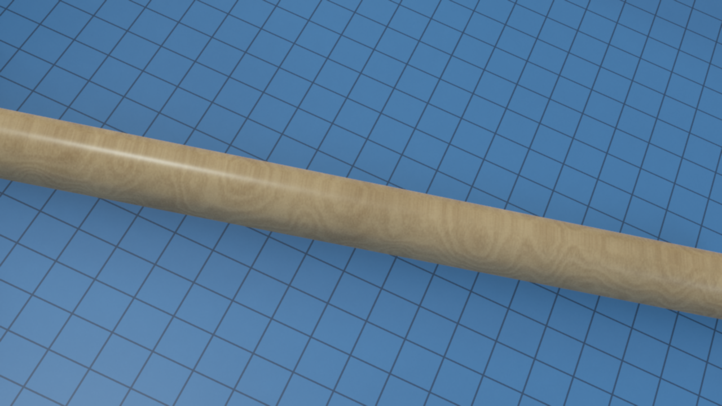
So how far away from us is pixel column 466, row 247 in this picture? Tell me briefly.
413mm from the camera.
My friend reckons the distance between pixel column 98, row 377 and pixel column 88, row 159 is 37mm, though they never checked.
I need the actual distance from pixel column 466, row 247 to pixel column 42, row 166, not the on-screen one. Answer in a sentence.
I'd say 152mm.
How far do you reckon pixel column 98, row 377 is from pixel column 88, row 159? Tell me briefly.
Approximately 76mm.
